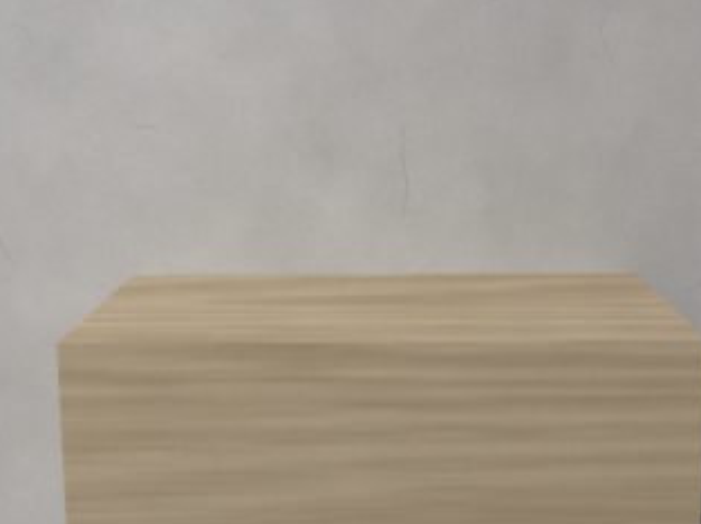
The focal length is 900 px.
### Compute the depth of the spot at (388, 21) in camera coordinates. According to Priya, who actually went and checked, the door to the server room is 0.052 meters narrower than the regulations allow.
0.218 meters

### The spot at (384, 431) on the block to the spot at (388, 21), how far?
0.099 meters

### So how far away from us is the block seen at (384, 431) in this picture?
0.185 meters

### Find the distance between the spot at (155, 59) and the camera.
0.223 meters

